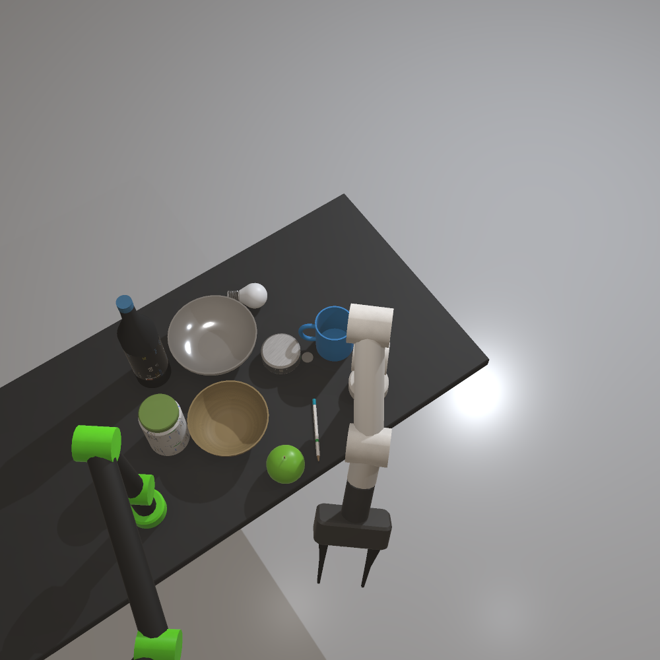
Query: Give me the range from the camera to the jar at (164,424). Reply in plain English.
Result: Depth: 1.68 meters.
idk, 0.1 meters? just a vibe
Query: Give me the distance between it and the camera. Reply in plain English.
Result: Maybe 1.68 meters.
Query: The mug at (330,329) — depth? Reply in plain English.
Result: Approximately 1.93 meters.
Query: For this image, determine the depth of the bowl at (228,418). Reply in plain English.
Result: The depth is 1.83 meters.
